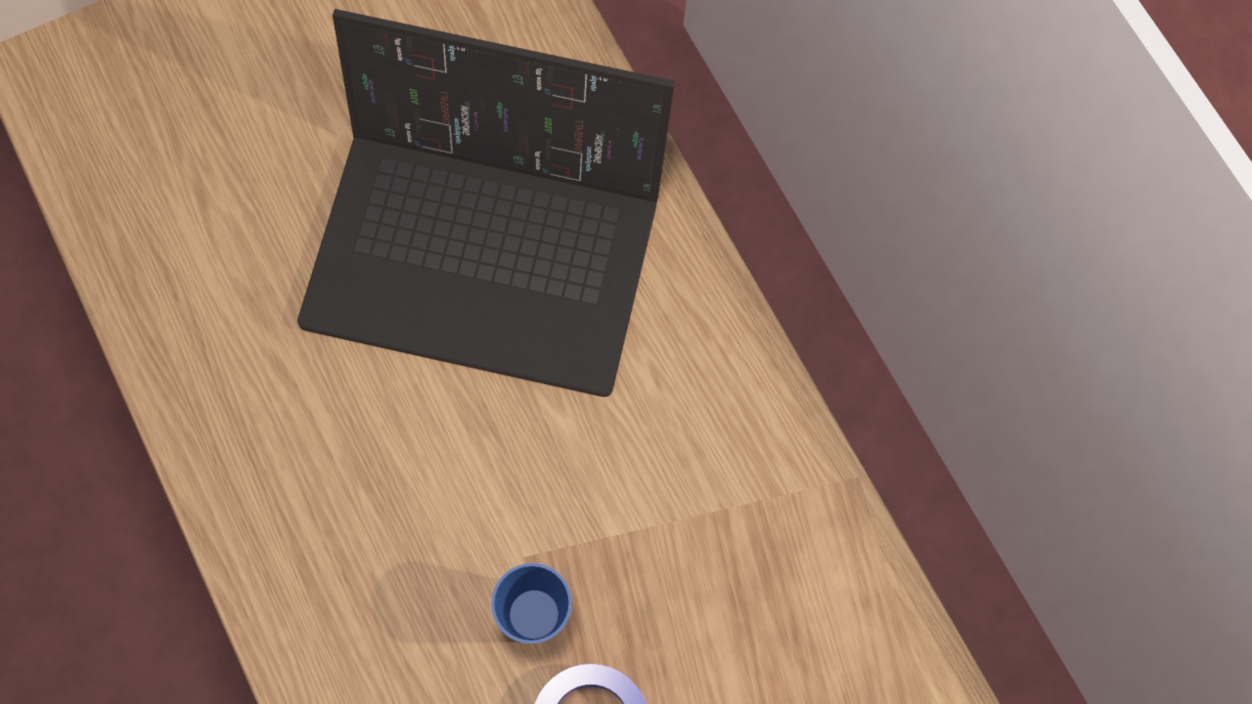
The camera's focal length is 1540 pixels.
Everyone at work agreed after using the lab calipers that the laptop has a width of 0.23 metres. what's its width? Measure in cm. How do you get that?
Physical span ≈ 23.0 cm, as given
Answer: 23.0 cm
